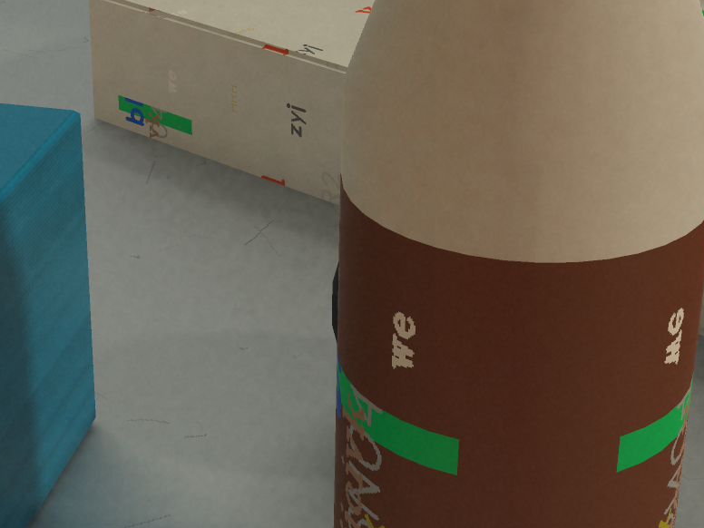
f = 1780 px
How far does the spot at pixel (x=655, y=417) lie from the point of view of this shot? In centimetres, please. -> 20.2
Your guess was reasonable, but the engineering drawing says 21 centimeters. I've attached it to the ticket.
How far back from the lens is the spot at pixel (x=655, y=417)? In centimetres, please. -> 21
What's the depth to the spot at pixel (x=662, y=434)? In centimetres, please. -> 21.3
